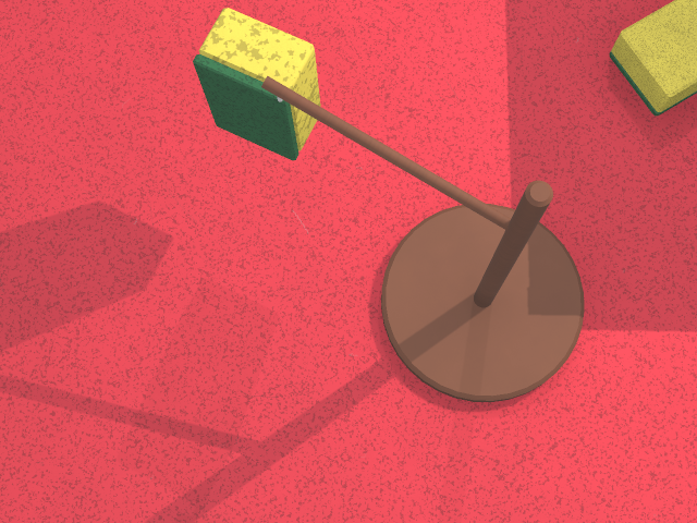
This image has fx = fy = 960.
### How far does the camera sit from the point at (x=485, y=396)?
~0.644 m

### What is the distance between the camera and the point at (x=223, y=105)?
~0.549 m

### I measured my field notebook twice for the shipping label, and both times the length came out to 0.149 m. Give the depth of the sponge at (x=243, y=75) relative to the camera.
~0.506 m

